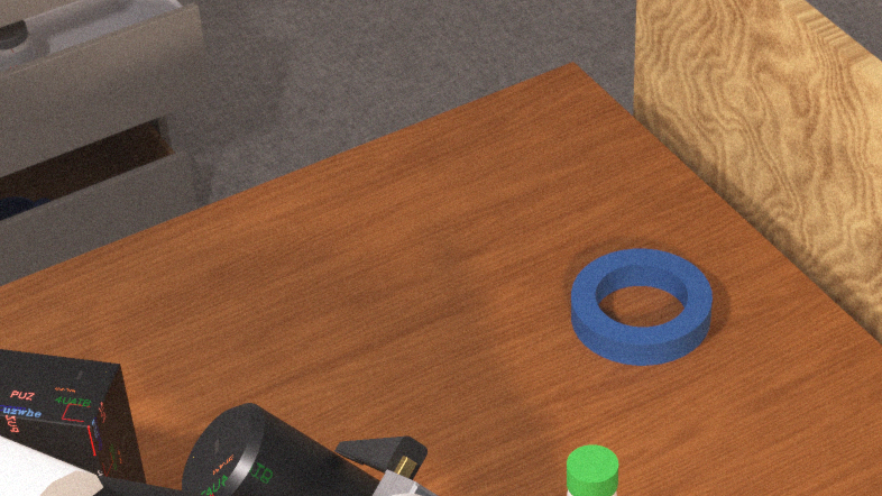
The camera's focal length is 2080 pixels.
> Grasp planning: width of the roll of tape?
0.11 m
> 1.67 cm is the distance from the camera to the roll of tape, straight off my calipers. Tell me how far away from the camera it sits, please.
That 1.67 cm doesn't fit this picture. I'd estimate 1.67 m.
